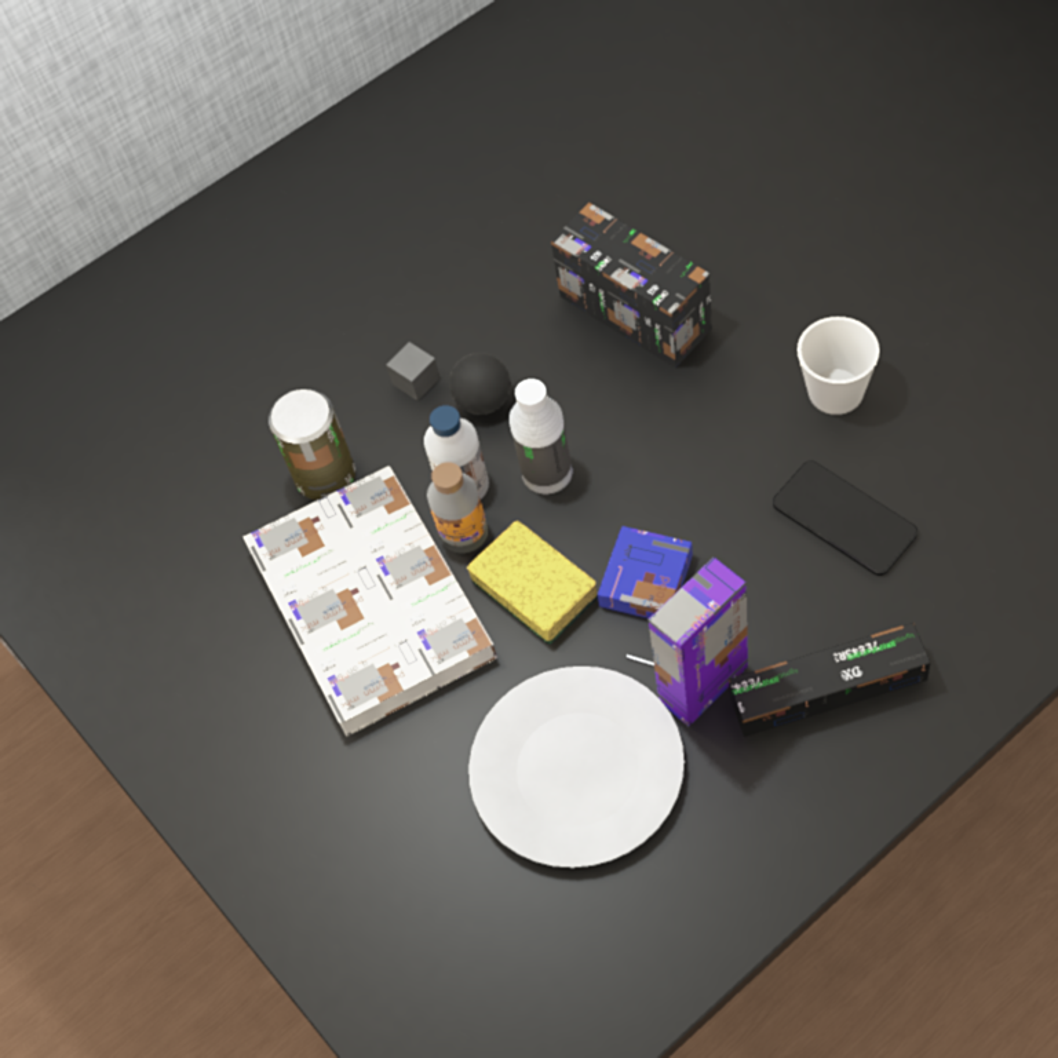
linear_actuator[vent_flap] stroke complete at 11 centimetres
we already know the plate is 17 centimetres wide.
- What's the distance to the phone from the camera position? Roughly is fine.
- The camera is separated from the phone by 154 centimetres.
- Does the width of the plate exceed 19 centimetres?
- no
